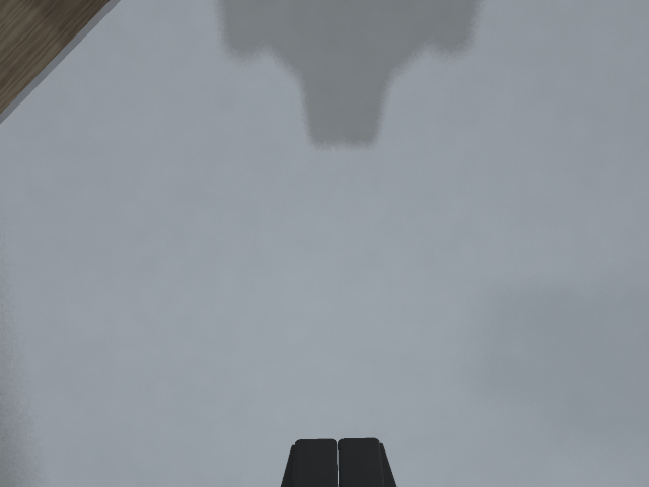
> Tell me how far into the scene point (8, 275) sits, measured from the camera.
6.1 inches
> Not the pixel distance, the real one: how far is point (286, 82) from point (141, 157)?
1.5 inches
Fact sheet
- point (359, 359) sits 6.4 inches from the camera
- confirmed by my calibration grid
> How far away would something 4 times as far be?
25.6 inches
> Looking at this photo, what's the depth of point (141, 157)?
5.7 inches
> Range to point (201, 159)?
5.7 inches
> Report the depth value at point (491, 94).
5.4 inches
